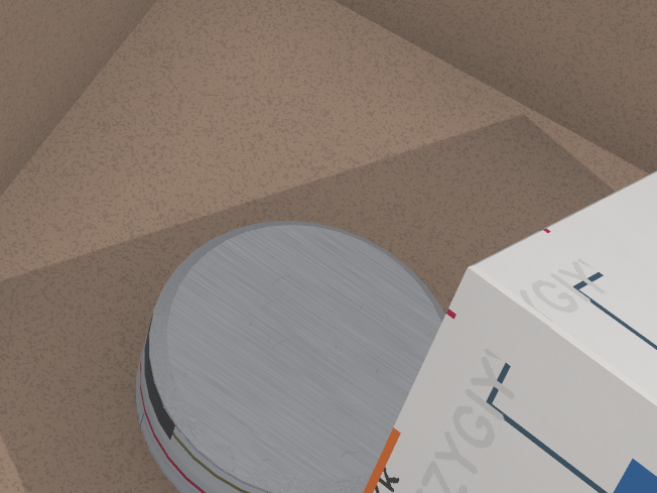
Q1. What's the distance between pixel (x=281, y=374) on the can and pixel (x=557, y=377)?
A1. 6 in

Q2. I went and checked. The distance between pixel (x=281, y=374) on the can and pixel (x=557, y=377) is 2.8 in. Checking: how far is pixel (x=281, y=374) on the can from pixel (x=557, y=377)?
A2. 2.8 in

